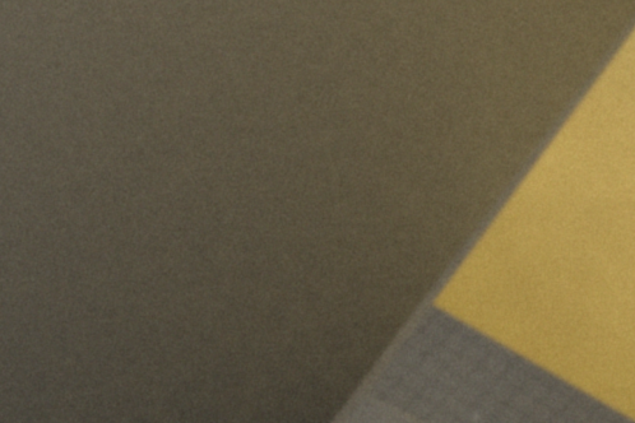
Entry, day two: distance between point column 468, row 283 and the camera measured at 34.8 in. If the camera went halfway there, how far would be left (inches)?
17.4 in
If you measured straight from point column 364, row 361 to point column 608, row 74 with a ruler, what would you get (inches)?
~9.9 in
